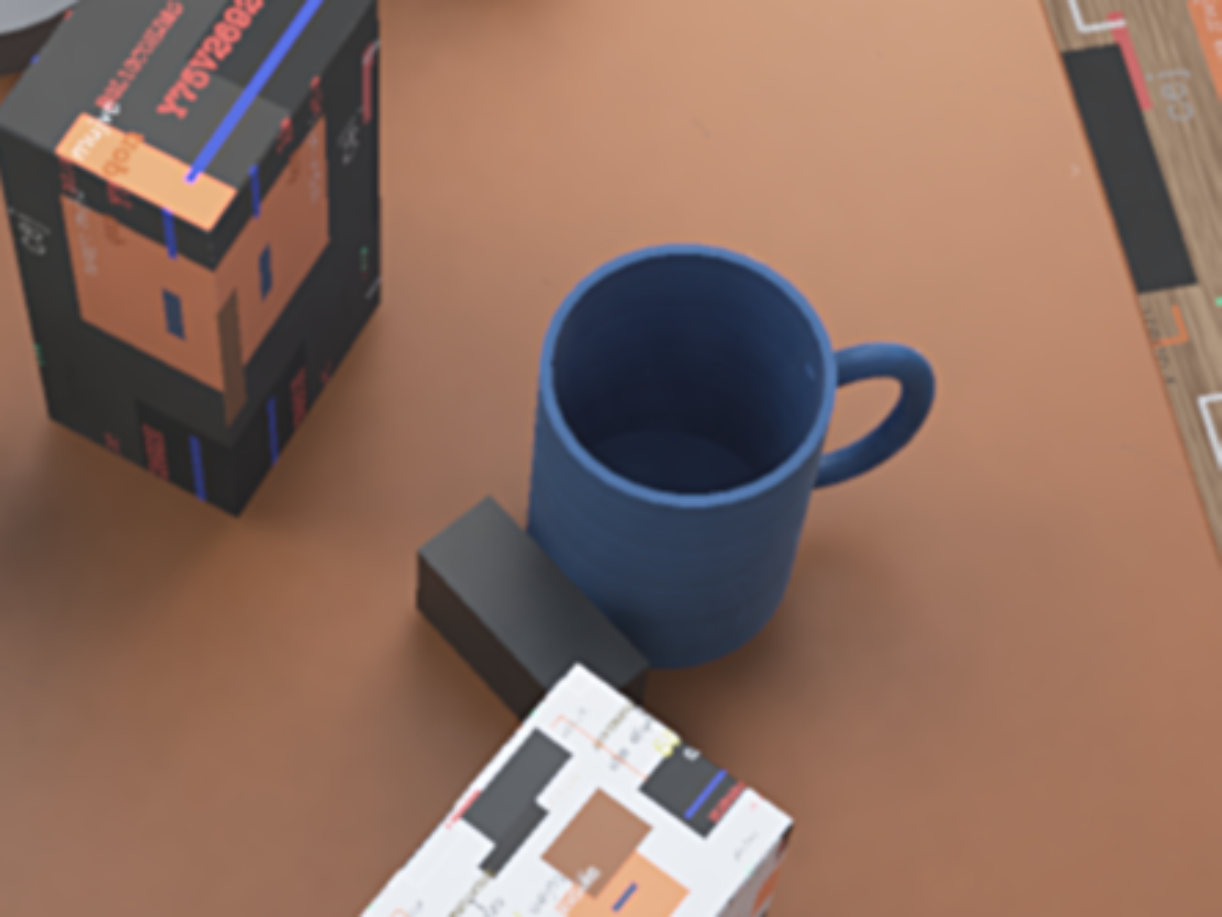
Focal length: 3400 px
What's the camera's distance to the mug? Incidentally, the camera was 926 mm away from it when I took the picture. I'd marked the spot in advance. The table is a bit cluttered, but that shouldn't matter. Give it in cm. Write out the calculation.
Depth ≈ 92.6 cm, as given
So the depth is 92.6 cm.
